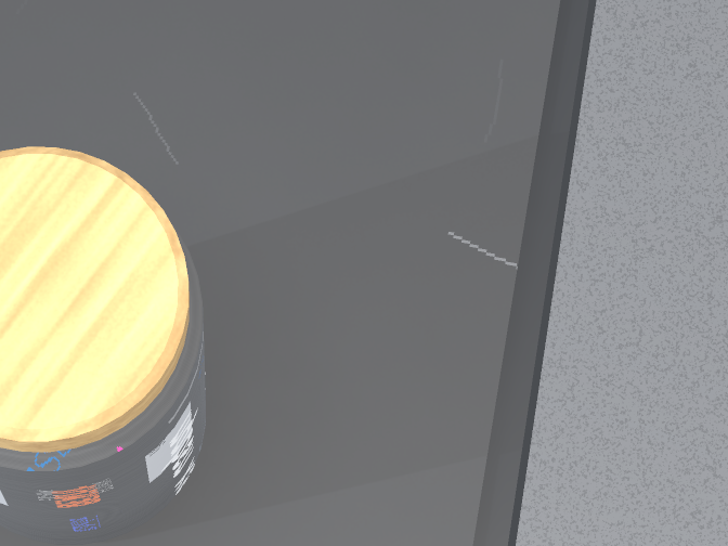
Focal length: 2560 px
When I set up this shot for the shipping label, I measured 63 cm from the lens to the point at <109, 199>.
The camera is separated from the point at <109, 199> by 63 cm.
